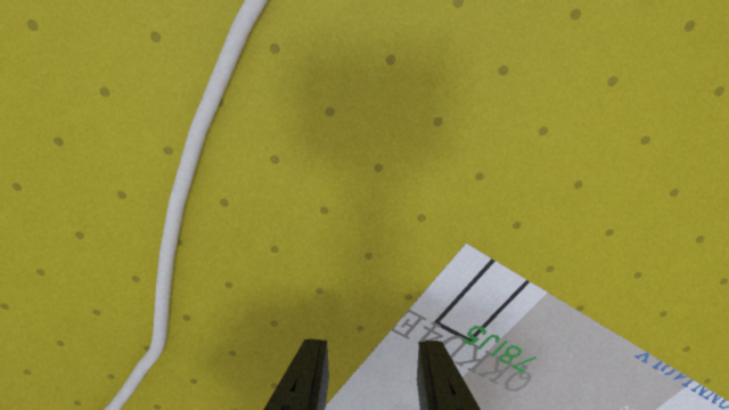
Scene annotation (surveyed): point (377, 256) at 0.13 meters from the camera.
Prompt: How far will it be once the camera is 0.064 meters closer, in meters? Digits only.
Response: 0.066

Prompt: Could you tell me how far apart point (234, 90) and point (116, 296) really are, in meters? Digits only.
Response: 0.081

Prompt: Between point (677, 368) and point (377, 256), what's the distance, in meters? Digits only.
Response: 0.121

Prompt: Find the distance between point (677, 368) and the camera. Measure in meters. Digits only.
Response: 0.152

